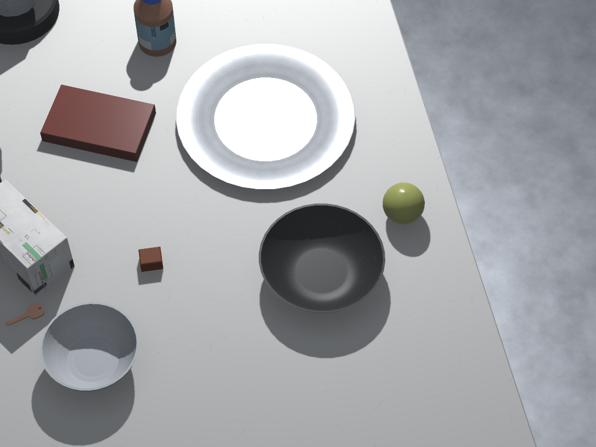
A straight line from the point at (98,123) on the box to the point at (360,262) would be 1.4ft long.
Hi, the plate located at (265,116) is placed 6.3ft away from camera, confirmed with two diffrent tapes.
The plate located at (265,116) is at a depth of 6.3ft.
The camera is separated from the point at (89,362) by 5.6ft.
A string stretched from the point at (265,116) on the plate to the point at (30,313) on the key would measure 1.4ft.
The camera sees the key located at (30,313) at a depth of 5.8ft.
